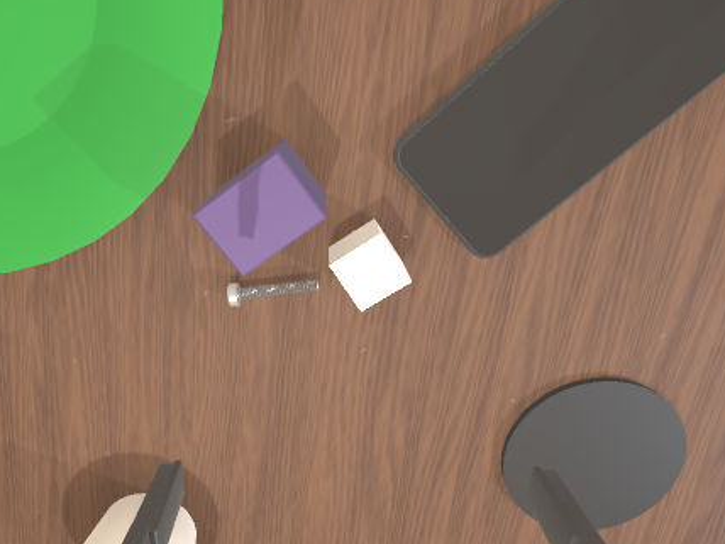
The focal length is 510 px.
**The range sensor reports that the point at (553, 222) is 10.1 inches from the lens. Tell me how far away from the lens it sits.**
10.1 inches

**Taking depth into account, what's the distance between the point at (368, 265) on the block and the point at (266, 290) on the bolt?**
2.2 inches

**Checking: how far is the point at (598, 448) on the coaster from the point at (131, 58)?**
12.2 inches

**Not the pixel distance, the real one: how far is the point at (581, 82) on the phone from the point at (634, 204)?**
2.7 inches

